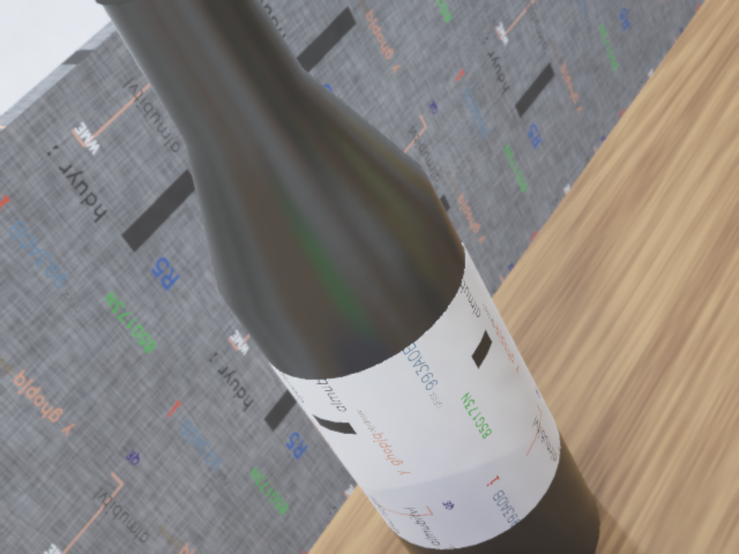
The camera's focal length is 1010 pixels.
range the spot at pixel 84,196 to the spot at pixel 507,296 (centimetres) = 27.4
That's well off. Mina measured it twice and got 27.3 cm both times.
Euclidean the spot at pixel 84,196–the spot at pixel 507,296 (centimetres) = 27.3
